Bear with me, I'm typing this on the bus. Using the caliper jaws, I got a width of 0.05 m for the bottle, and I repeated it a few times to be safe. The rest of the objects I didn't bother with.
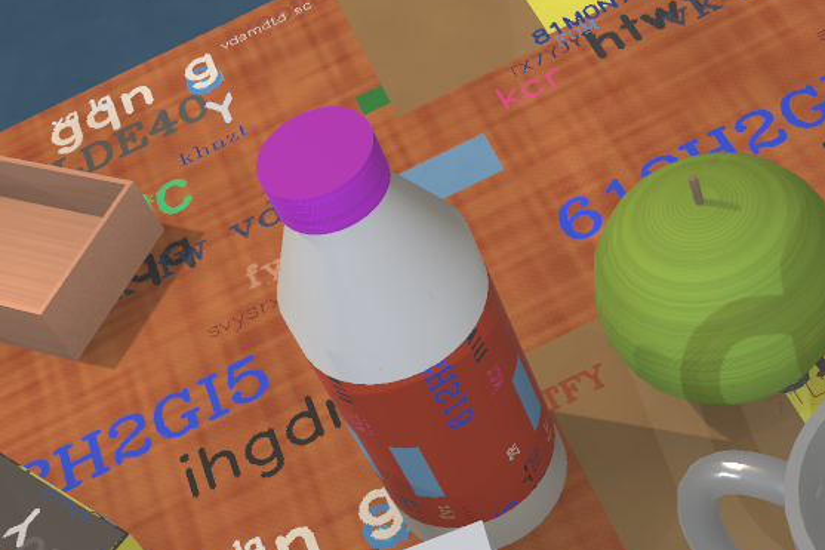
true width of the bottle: 0.05 m
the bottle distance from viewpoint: 0.41 m
